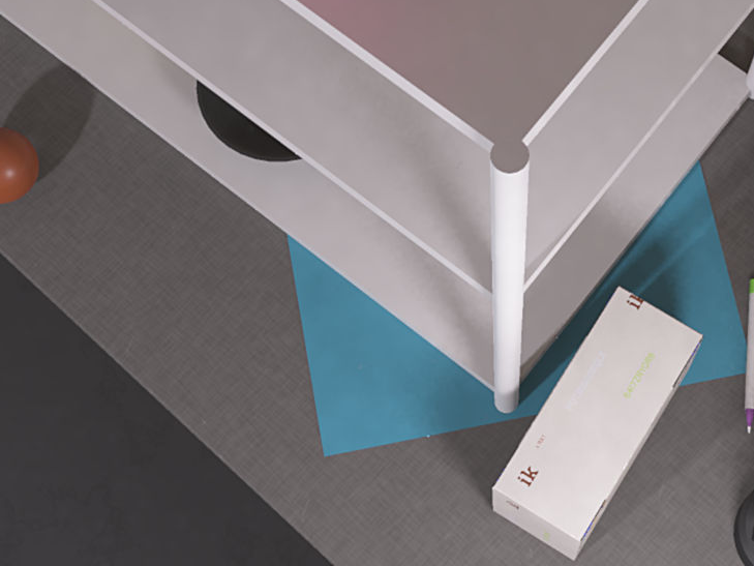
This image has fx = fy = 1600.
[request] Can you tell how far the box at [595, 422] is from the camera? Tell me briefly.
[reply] I'd estimate 41.7 inches.
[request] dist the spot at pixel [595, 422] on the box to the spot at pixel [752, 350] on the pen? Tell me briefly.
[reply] Roughly 6.6 inches.
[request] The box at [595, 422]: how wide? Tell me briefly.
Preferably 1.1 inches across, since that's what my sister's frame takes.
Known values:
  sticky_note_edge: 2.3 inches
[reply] Around 2.7 inches, I'd say.
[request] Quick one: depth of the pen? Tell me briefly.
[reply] About 46 inches.
